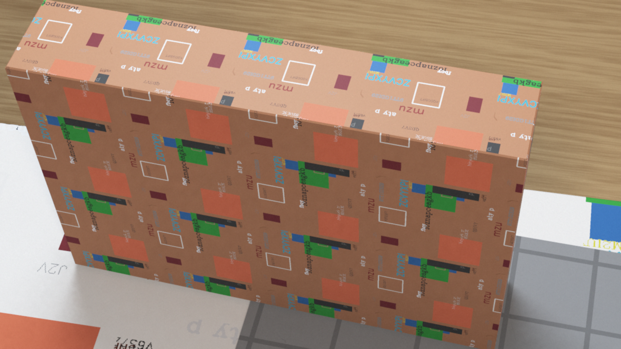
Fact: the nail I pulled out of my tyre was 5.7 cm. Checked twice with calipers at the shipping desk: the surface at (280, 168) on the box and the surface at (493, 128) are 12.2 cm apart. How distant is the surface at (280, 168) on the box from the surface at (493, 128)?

12.2 cm

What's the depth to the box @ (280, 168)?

64.8 cm

